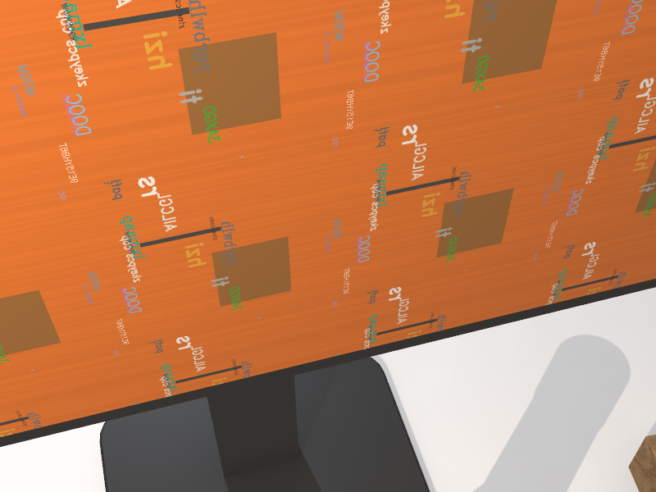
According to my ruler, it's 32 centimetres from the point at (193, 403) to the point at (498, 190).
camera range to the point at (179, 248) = 40.9 centimetres
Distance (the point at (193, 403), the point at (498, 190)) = 32 centimetres
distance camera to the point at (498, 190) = 44.4 centimetres
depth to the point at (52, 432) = 49.6 centimetres
